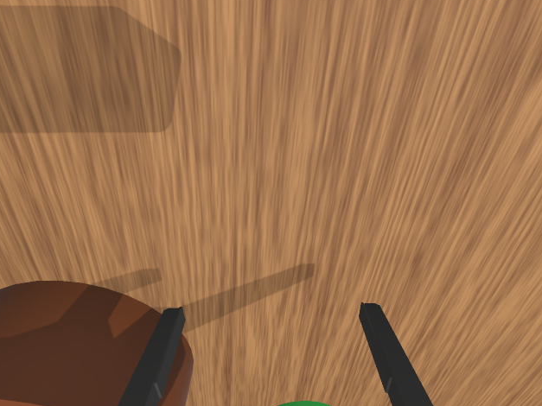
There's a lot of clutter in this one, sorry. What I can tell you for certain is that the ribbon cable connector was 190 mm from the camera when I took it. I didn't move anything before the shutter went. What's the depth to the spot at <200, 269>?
126 mm.

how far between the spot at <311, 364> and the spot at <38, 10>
194 mm.

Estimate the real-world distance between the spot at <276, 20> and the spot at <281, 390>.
196 mm.

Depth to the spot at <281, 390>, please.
177 mm.

